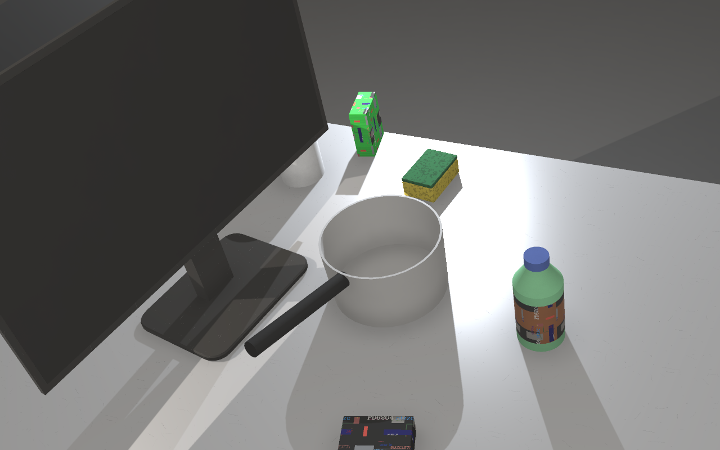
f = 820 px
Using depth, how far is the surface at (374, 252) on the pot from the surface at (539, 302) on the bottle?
Approx. 0.318 metres.
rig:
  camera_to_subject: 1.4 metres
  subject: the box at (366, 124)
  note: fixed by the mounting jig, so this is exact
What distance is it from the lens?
1.4 metres.
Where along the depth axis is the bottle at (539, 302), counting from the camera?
Approx. 0.996 metres.
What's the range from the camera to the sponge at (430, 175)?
Approx. 1.317 metres.
